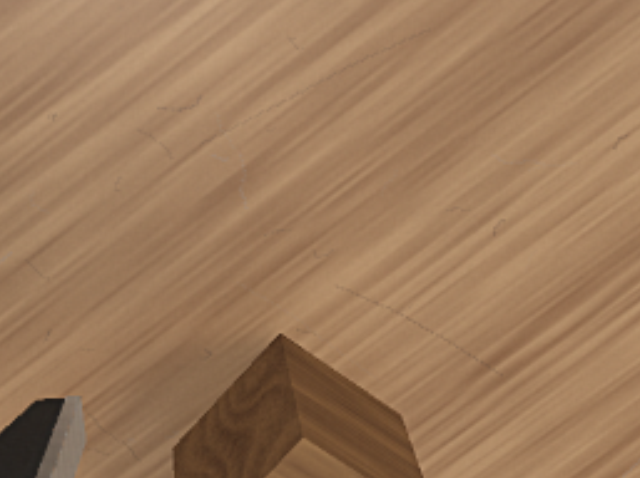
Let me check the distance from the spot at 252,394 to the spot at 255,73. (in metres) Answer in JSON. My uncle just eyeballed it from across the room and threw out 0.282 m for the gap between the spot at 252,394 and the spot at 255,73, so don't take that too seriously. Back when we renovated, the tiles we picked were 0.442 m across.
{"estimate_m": 0.057}

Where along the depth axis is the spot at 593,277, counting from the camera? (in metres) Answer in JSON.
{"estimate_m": 0.226}

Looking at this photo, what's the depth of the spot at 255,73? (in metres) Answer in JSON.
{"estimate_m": 0.198}

